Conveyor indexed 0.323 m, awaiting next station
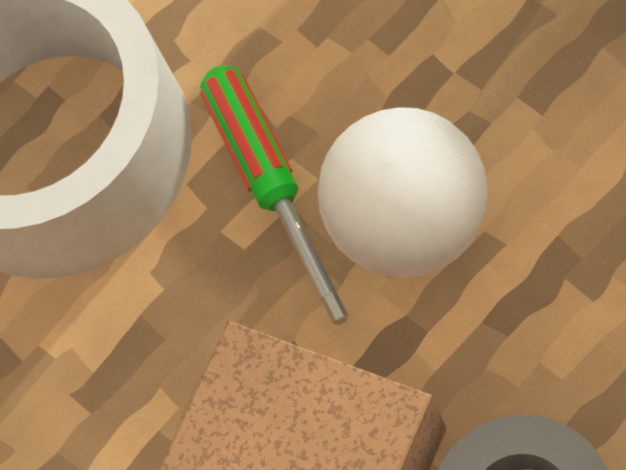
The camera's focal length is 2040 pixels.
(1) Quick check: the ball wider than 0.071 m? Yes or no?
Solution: No
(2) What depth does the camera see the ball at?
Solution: Its depth is about 0.653 m.
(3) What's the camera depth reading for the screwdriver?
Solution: Looks like 0.708 m.
